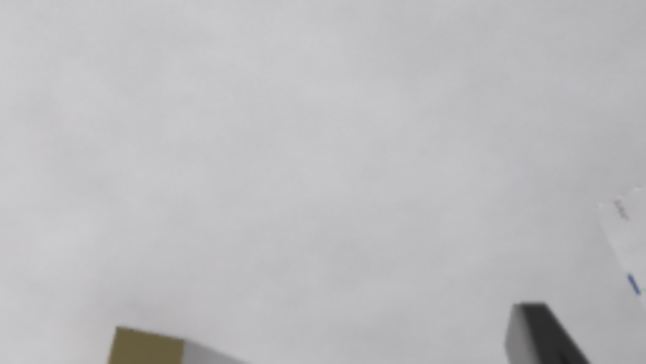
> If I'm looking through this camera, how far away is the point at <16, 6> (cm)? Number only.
26.5
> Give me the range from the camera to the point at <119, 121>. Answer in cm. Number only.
29.6
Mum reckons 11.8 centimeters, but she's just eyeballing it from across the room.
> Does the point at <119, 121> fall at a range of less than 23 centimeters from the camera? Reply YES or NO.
NO.
